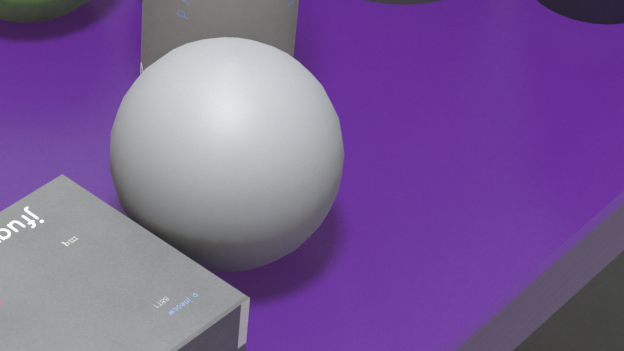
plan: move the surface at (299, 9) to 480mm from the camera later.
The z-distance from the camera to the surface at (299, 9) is 658mm.
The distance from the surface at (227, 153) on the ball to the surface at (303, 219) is 32mm.
